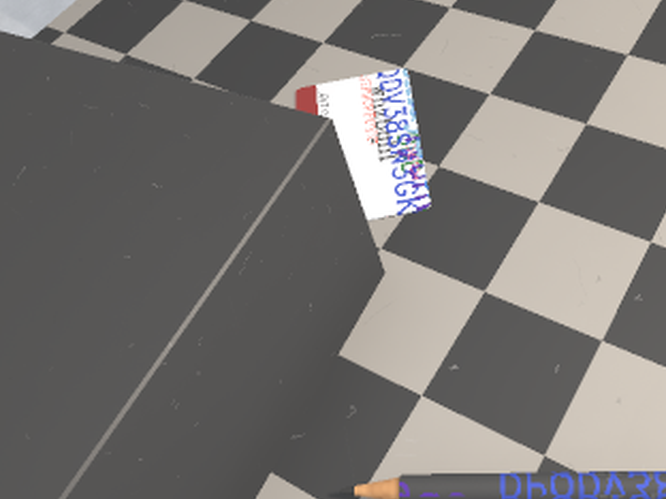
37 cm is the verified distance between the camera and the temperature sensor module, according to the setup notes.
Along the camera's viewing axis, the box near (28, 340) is 18.8 cm out.
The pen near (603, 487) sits 20 cm from the camera.
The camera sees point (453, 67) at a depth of 33.3 cm.
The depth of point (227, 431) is 21 cm.
